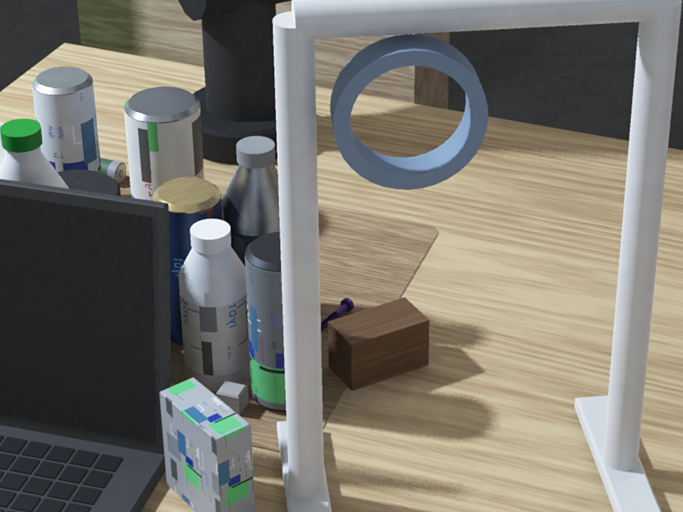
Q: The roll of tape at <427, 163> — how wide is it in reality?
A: Somewhere near 0.095 metres.
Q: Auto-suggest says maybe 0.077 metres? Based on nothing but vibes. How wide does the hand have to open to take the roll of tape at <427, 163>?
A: Close to 0.095 metres.
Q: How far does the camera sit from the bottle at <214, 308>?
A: It's roughly 1.303 metres from the lens.
